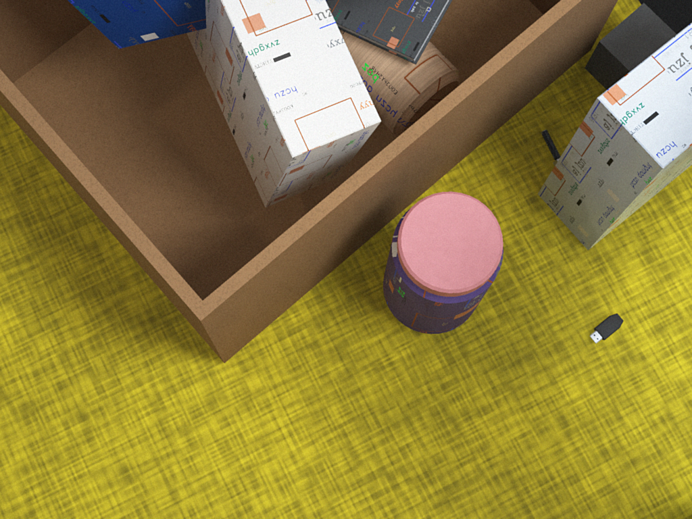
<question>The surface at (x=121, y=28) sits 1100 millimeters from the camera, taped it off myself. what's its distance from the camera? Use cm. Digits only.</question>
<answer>110</answer>
